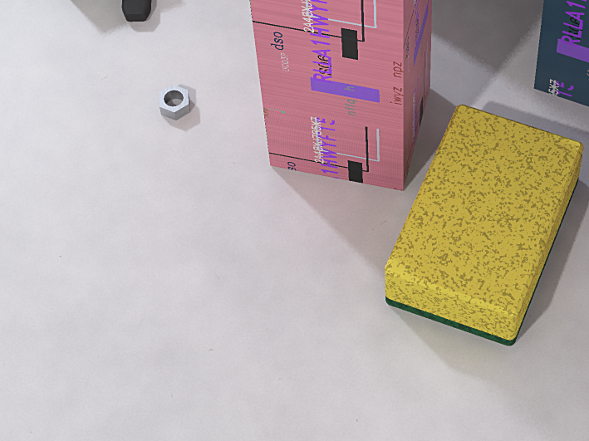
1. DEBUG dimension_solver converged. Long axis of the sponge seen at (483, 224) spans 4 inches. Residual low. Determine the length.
4 inches
